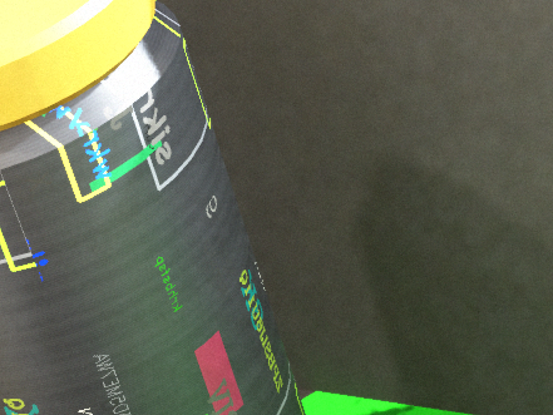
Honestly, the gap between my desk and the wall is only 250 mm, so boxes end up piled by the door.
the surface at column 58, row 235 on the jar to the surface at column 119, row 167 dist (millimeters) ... 17
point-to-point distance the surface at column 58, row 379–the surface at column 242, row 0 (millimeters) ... 98
